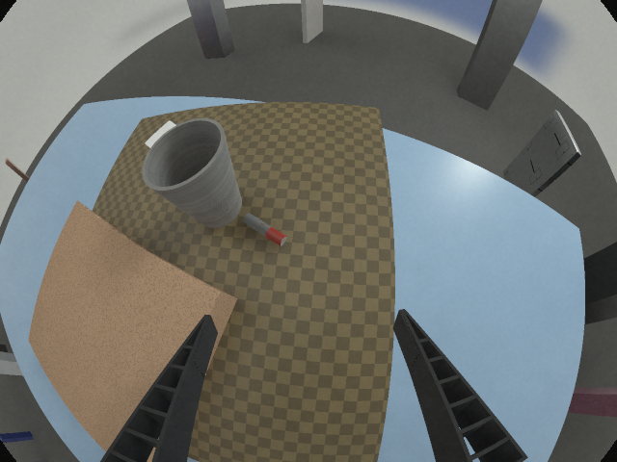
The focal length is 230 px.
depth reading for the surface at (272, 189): 23 cm
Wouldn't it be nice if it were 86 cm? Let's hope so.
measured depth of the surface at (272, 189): 23 cm
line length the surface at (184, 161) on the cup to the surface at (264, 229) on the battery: 10 cm
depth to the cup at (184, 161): 19 cm
